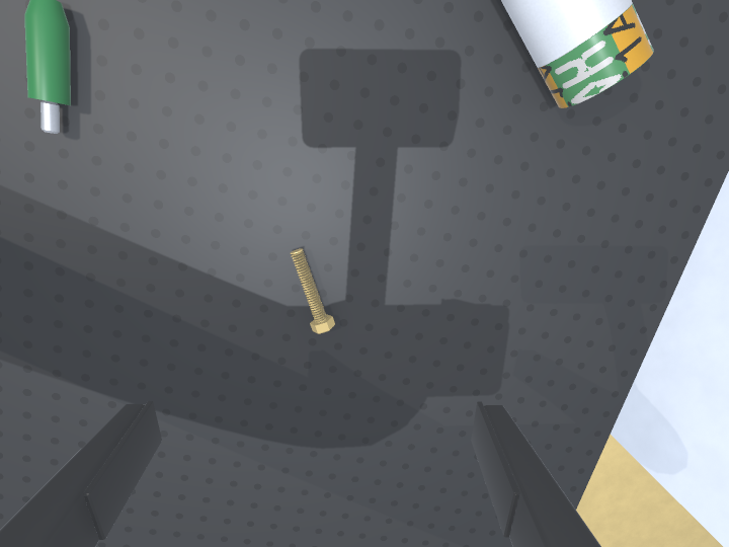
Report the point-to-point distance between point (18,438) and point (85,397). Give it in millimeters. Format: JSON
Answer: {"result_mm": 40}
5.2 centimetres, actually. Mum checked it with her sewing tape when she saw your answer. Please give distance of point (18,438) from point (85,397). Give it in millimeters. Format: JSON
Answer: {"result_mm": 52}
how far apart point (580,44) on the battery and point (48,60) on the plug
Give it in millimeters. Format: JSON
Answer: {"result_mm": 239}
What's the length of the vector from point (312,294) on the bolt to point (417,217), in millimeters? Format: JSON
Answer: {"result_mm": 75}
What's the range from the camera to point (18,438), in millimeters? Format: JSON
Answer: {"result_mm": 249}
